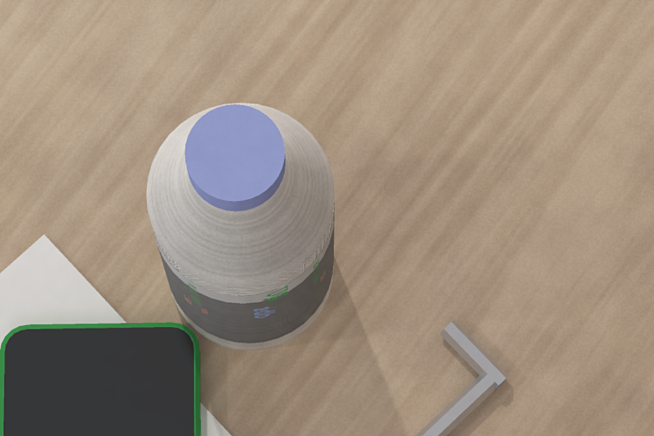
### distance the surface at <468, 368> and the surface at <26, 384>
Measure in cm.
15.8 centimeters

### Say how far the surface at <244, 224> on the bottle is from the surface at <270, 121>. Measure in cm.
3.7 centimeters

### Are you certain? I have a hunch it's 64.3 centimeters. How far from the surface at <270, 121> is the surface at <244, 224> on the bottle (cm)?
3.7 centimeters

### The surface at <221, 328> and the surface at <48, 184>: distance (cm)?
9.6 centimeters

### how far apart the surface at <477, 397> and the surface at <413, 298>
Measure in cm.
4.4 centimeters

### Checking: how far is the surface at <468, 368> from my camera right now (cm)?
90.4 centimeters

